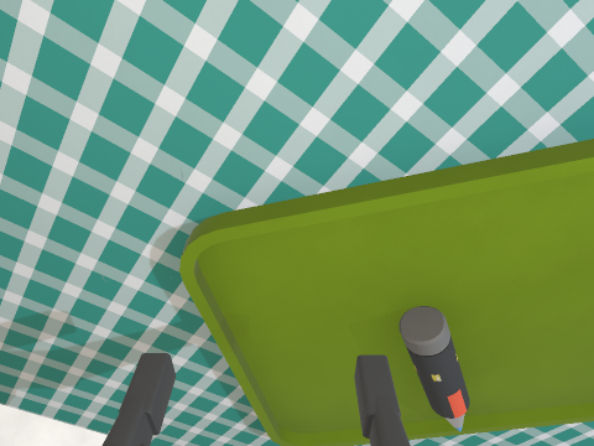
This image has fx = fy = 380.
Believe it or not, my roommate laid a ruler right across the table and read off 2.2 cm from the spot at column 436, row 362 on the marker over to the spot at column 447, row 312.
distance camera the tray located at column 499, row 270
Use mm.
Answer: 151
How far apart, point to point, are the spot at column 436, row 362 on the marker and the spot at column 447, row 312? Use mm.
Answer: 22
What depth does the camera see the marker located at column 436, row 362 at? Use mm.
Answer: 154
